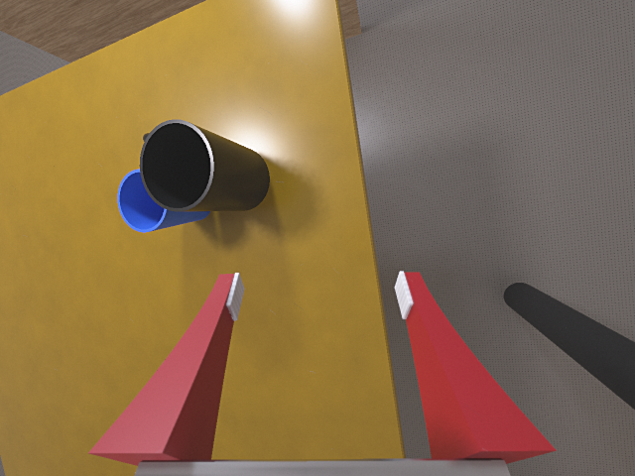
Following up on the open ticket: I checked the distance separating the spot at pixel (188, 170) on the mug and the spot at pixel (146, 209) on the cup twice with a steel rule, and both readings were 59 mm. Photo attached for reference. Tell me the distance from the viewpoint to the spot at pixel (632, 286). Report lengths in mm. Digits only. 608
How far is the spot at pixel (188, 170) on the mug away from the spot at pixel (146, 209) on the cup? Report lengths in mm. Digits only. 59
